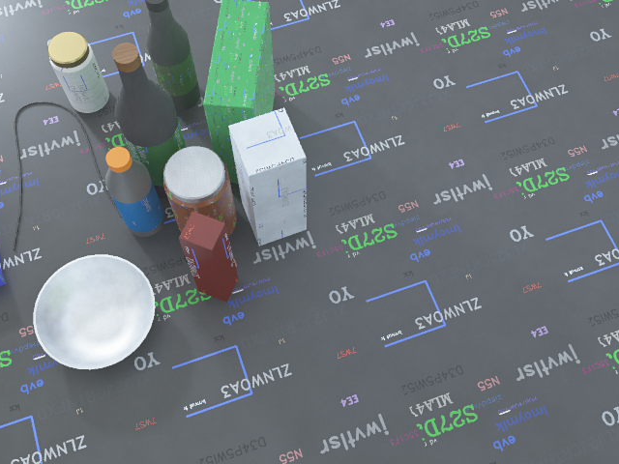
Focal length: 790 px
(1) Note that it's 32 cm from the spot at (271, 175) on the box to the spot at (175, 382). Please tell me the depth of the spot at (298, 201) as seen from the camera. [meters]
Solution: 1.067 meters
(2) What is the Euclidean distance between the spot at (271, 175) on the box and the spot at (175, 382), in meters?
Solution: 0.32 meters
